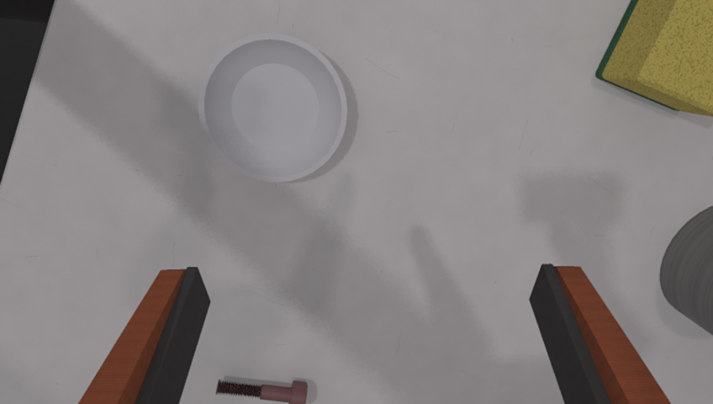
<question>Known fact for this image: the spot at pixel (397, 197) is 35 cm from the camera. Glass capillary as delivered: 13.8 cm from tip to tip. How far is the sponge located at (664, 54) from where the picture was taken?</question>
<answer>28.5 cm</answer>
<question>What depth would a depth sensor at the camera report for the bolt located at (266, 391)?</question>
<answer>37.6 cm</answer>
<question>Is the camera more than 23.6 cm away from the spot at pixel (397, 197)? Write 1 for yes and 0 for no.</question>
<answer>1</answer>
